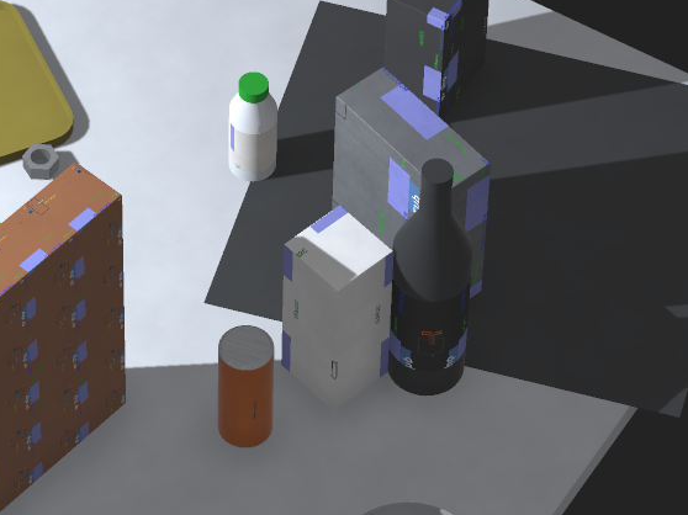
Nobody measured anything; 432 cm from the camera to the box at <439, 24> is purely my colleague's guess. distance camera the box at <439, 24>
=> 483 cm.
